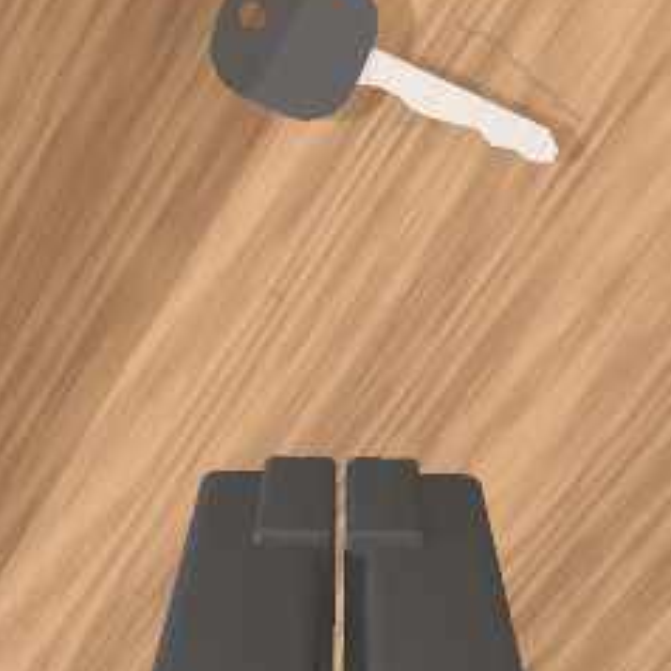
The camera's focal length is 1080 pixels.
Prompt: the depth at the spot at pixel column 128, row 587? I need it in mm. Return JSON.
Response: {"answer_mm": 191}

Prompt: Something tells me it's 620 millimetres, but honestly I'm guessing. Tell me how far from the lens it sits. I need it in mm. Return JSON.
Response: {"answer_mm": 191}

